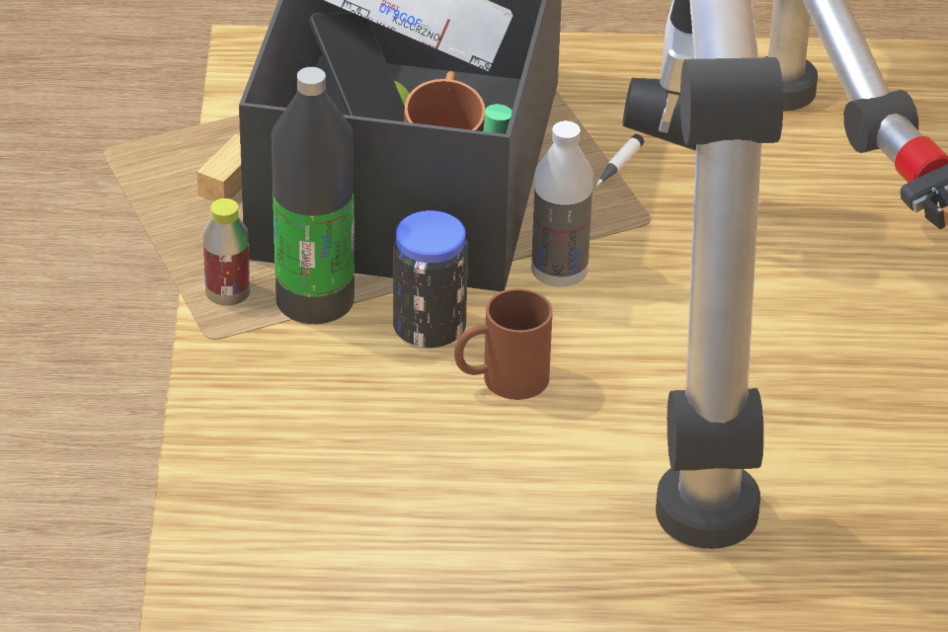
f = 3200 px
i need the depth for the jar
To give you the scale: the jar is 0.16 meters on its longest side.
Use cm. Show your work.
Real size = 16.0 cm (from the question)
Edges: (430, 211), (430, 347)
Apparent size = 347 − 211 = 136 px
Distance from the camera = focal length × real size ÷ apparent size = 3200 × 16.0 ÷ 136 = 376.5 cm
